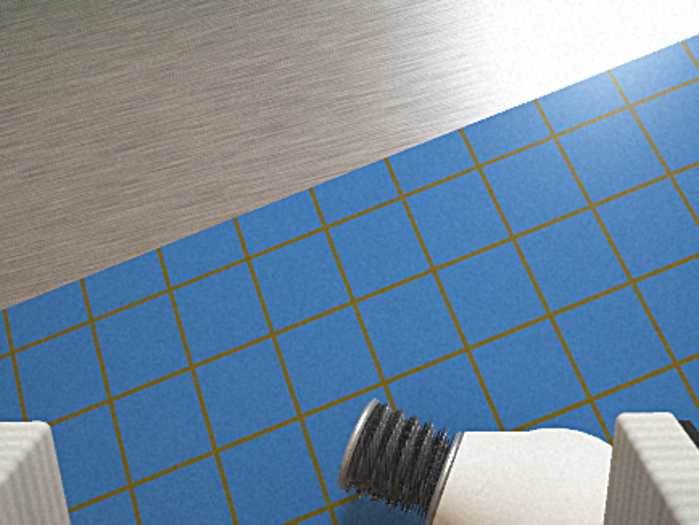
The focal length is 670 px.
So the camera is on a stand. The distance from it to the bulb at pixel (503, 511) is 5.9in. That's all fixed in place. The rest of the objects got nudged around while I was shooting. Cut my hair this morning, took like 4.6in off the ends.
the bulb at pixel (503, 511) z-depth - 5.9in.
